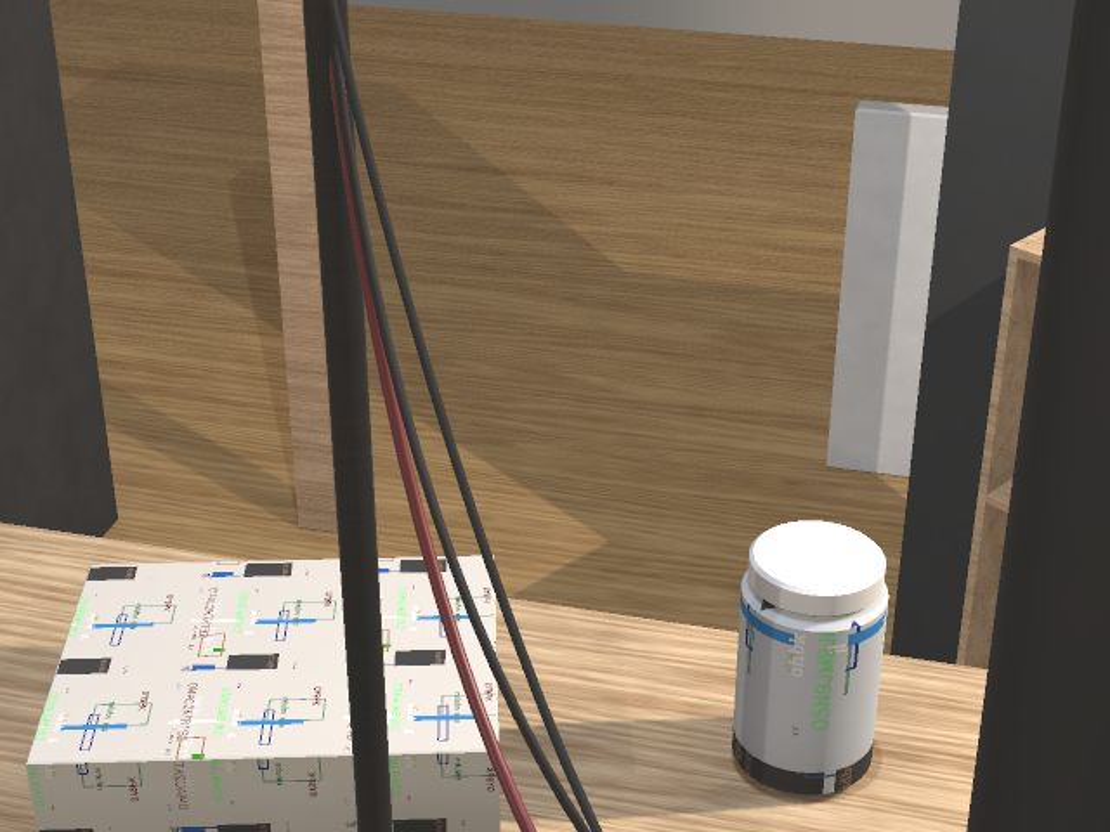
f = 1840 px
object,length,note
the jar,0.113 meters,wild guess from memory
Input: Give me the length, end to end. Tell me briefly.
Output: My estimate is 0.133 meters.
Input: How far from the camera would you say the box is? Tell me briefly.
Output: 0.878 meters.
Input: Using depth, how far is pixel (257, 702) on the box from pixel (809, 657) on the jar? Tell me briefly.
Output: 0.262 meters or so.
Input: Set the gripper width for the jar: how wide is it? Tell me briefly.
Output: It measures about 0.067 meters.
